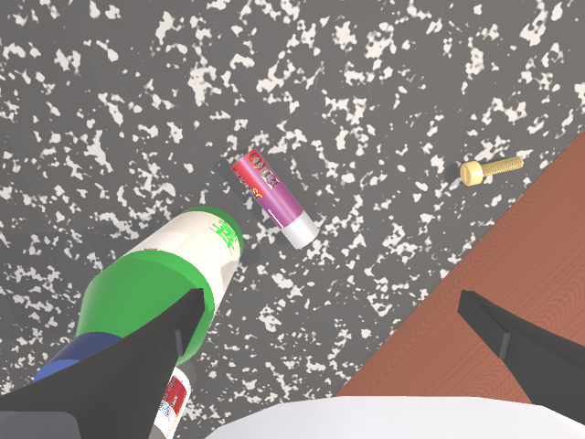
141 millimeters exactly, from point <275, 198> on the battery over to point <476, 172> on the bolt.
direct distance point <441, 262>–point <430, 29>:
170 millimeters
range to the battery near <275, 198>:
216 millimeters
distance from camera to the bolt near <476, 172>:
214 millimeters
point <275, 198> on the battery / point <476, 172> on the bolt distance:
141 millimeters
